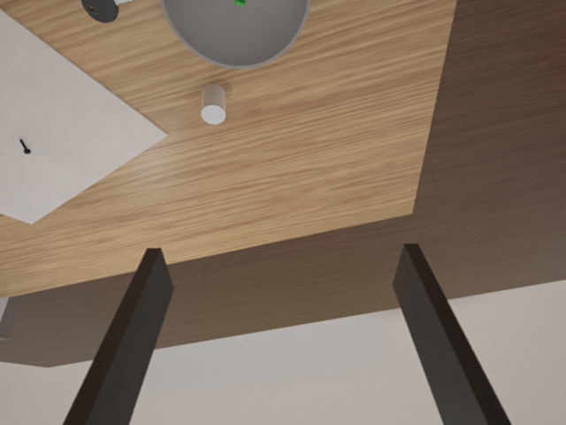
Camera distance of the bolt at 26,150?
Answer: around 0.39 m
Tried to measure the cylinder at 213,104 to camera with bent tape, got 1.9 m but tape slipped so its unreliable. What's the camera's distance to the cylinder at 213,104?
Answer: around 0.333 m
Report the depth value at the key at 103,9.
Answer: around 0.276 m
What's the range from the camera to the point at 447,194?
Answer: around 2.044 m
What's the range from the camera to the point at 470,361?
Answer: around 0.084 m
